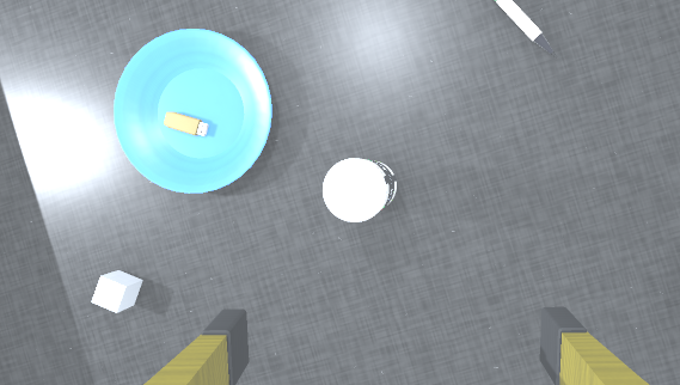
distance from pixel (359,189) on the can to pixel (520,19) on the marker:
26.1 centimeters
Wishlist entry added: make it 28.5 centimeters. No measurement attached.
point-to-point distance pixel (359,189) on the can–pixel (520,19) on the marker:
26.1 centimeters
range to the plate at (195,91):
52.9 centimeters
